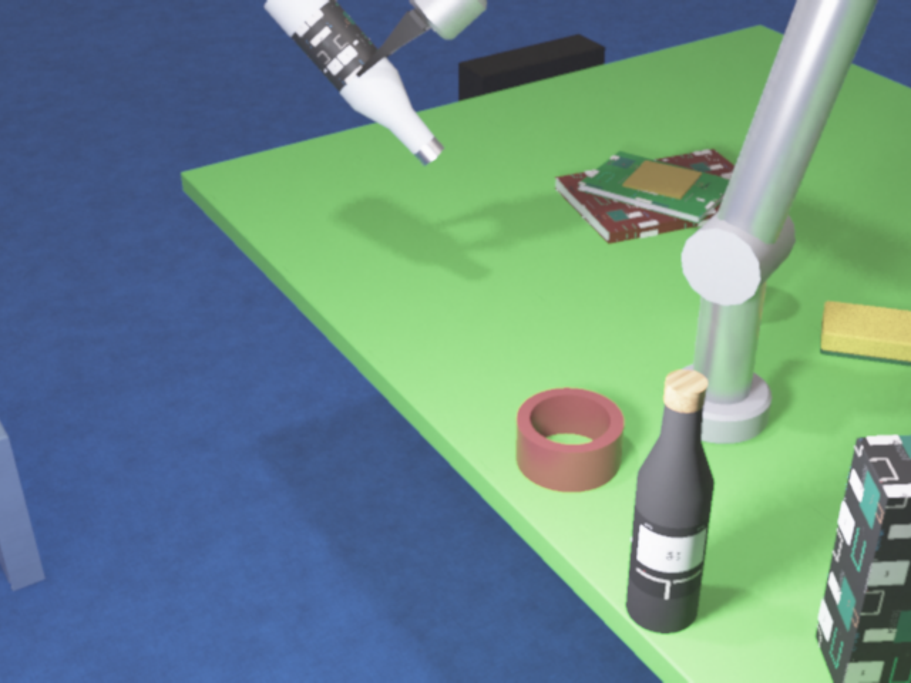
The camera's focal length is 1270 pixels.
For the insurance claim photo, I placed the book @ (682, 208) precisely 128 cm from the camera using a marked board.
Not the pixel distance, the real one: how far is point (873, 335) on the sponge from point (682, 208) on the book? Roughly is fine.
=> around 27 cm
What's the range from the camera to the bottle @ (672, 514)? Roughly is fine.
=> around 77 cm
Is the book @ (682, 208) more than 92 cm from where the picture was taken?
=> yes
